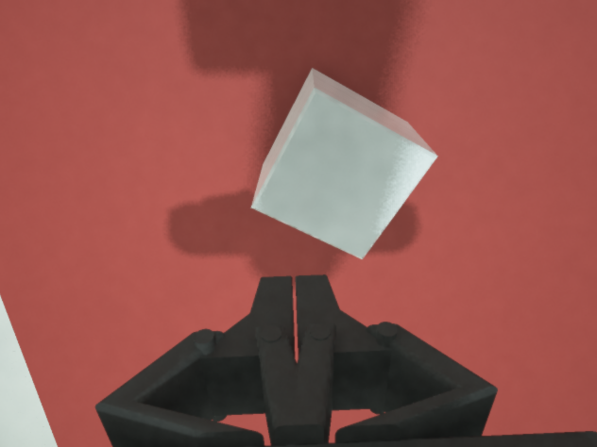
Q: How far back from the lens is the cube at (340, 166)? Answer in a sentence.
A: The camera sees the cube at (340, 166) at a depth of 12.8 cm.
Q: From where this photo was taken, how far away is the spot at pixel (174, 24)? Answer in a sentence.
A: Relative to the camera, the spot at pixel (174, 24) sits at a depth of 15 cm.
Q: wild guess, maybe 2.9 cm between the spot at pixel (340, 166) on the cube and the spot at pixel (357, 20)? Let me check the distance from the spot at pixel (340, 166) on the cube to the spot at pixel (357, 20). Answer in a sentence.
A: The straight-line distance between the spot at pixel (340, 166) on the cube and the spot at pixel (357, 20) is 6.1 cm.
